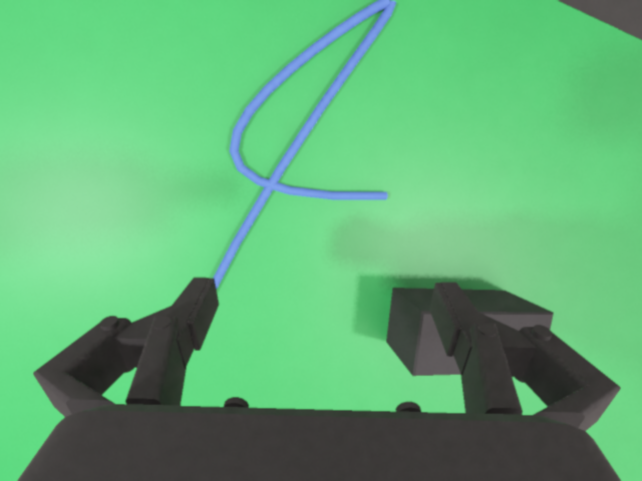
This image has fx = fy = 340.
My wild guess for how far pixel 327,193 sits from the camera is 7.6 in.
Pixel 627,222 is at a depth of 11.1 in.
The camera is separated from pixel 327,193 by 9 in.
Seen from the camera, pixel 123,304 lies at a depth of 8.7 in.
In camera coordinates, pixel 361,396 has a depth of 10.5 in.
